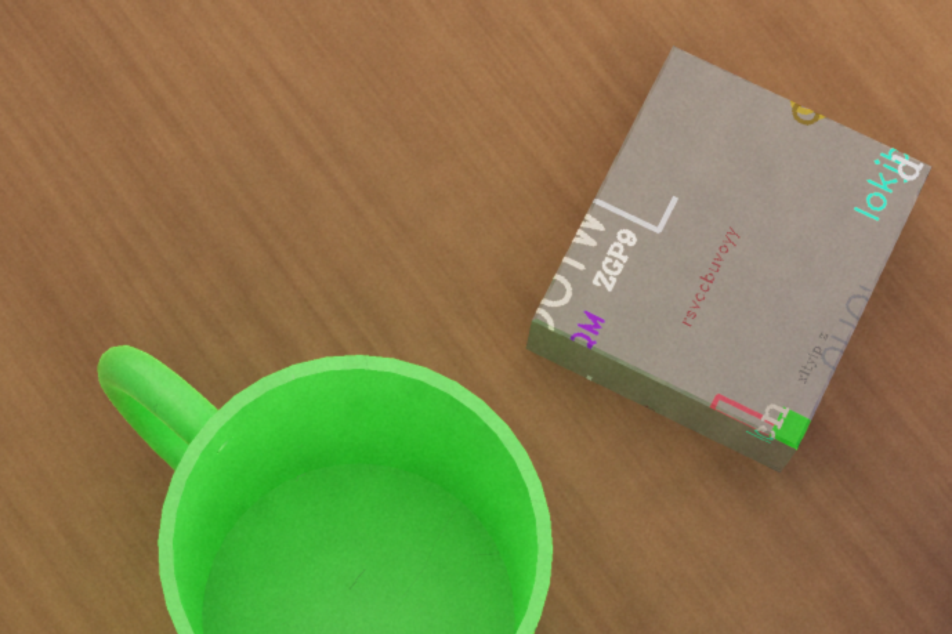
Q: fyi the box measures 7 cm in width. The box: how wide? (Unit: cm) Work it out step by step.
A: Real span: about 7.0 cm (your figure)
No estimate is needed, so the answer is 7.0 cm.
